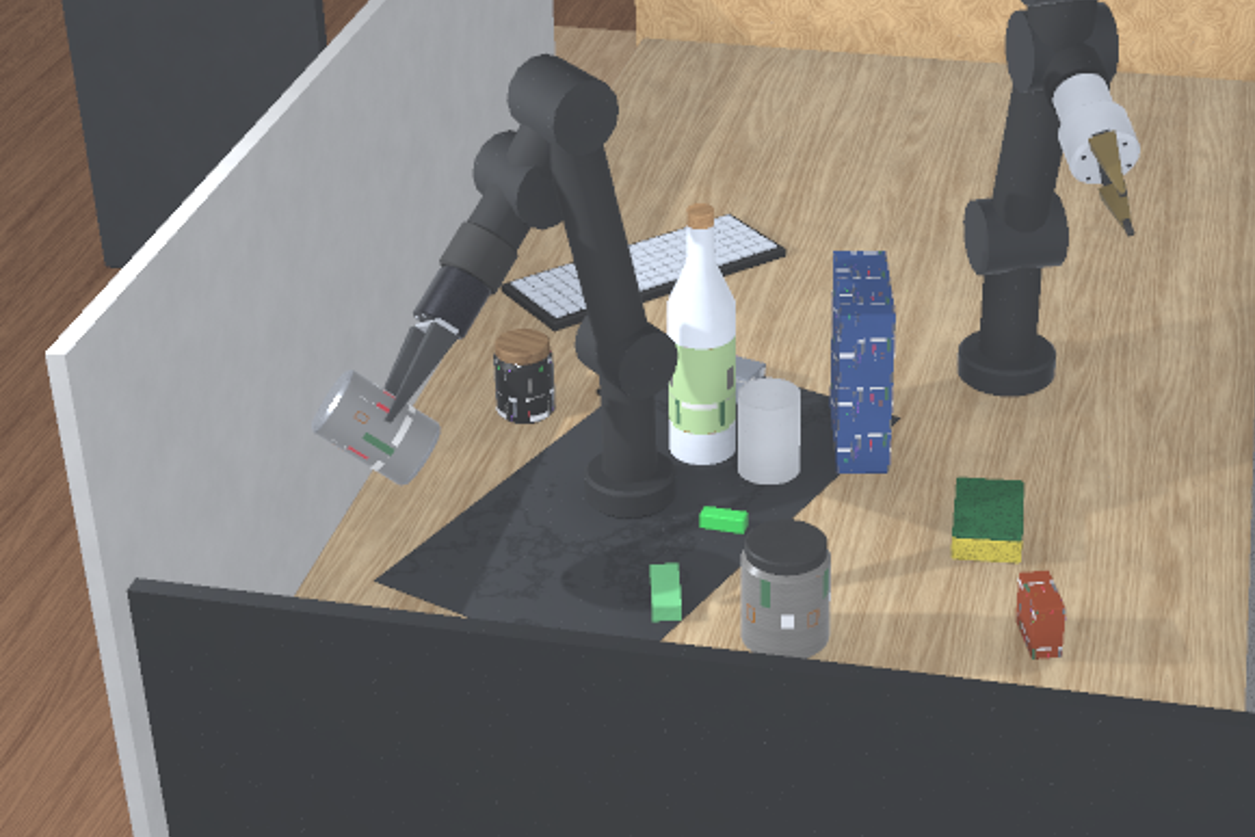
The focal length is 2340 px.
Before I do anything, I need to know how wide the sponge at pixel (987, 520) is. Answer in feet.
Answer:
The sponge at pixel (987, 520): about 0.2 feet.
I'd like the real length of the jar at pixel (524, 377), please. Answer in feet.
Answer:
Maybe 0.4 feet.
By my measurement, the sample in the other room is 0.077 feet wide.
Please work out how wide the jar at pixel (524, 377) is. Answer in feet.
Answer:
I'd estimate 0.2 feet.
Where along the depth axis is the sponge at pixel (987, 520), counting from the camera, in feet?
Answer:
That's 8.2 feet.
